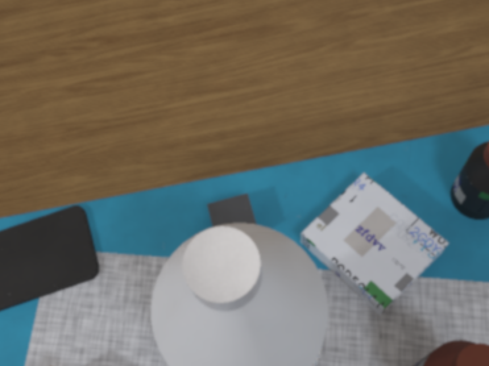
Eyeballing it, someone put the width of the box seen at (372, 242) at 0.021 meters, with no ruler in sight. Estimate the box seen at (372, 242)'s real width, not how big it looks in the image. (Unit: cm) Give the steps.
Depth: about 52.5 cm
Edge pixels: (332, 203), (414, 279)
Size in the image = sqrt((414 - 332)^2 + (279 - 203)^2) = 112 px
Focal length: about 630 px
Physical size = depth * size in the image / focal length = 52.5 * 112 / 630 = 9.3 cm
